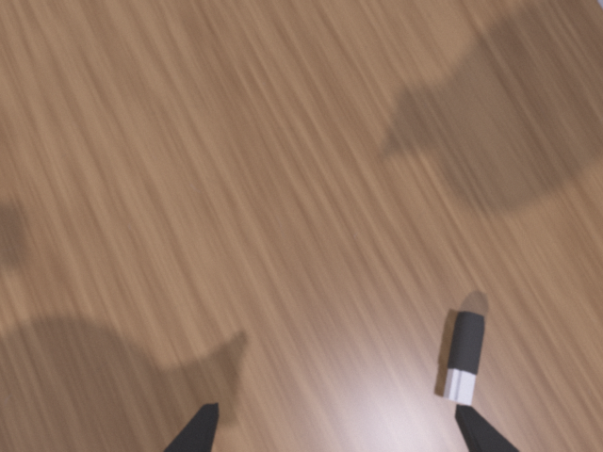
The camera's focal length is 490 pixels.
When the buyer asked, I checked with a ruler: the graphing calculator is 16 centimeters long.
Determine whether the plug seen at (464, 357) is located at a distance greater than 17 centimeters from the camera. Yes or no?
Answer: yes
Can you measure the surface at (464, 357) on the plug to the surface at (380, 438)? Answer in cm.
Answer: About 5.9 centimeters.
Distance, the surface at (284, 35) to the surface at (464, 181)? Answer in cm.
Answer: I get 13.8 centimeters.
